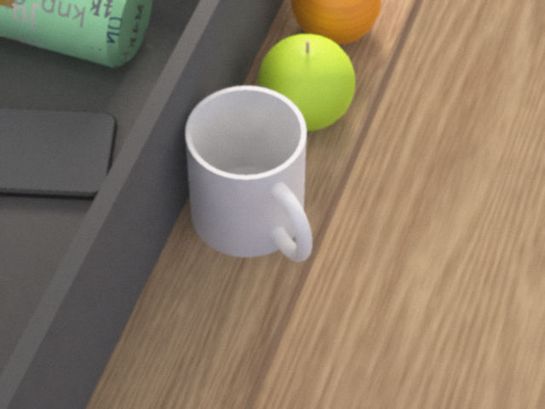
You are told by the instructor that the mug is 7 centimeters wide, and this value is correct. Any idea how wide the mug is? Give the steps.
True size = 7.0 cm (from the question)
Answer: 7.0 cm
